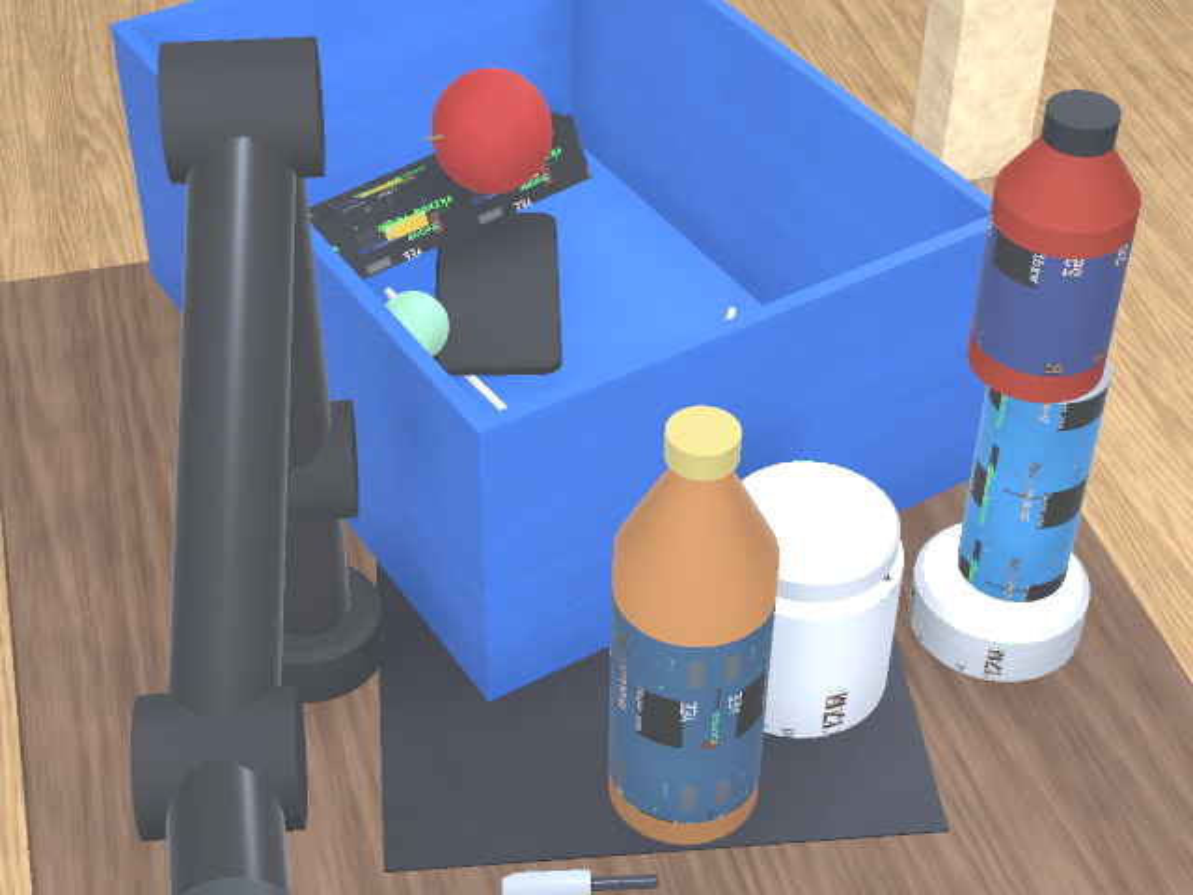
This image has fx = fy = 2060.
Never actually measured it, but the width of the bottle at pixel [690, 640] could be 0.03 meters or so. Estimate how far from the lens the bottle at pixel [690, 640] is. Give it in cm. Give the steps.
Real size ≈ 6.6 cm
Endpoints: (612, 622), (772, 628)
Size in the image = sqrt((772 - 612)^2 + (628 - 622)^2) = 160 px
Distance from the camera = focal length * real size / size in the image = 2060 * 6.6 / 160 = 85.0 cm
